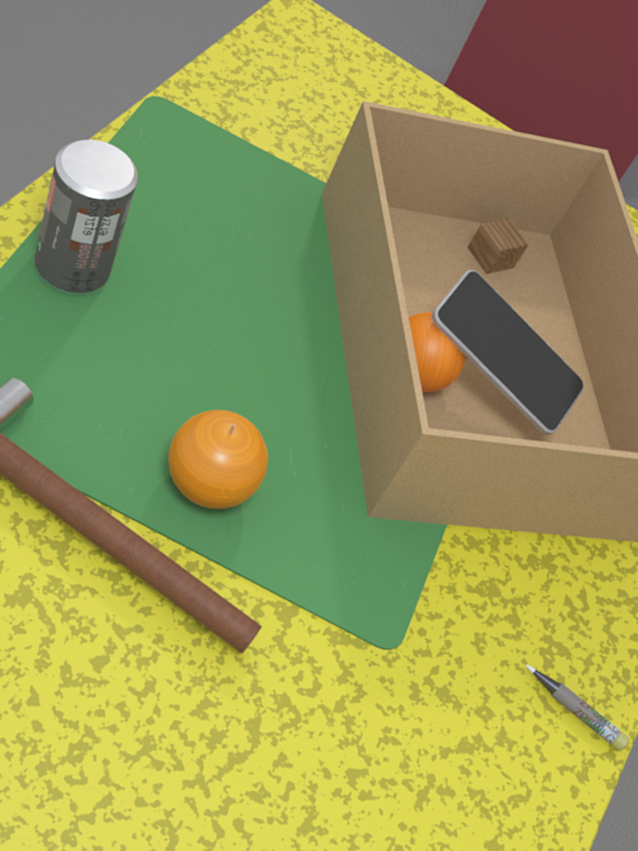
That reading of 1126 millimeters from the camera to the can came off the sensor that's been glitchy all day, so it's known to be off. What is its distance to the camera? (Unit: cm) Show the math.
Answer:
Real size ≈ 13.1 cm
Endpoints: (66, 291), (103, 142)
Size in pixels = sqrt((103 - 66)^2 + (291 - 142)^2) = 154 px
Focal length ≈ 1280 px
Depth = focal length * real size / size in pixels = 1280 * 13.1 / 154 = 108.9 cm
